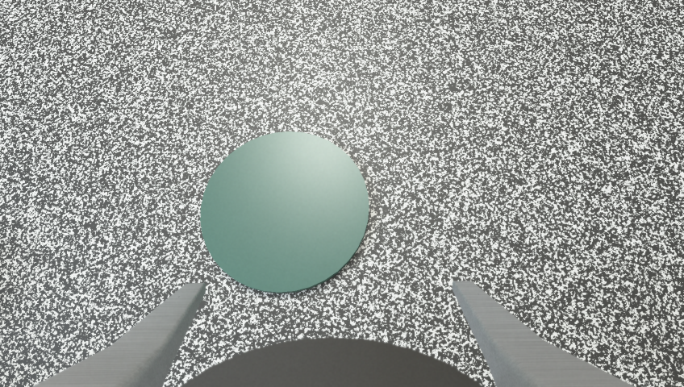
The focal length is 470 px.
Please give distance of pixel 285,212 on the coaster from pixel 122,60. 149 millimetres
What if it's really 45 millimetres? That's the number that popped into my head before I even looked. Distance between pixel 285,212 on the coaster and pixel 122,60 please 149 millimetres
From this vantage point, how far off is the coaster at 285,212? 243 millimetres
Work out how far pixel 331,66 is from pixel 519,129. 114 millimetres
